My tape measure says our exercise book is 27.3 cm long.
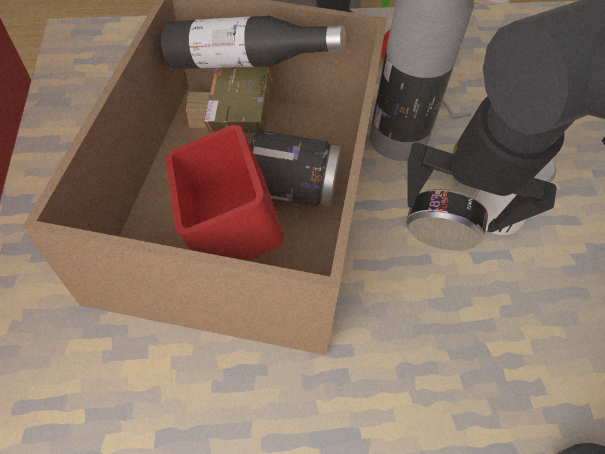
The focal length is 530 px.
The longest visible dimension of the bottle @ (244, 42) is 23.5 cm.
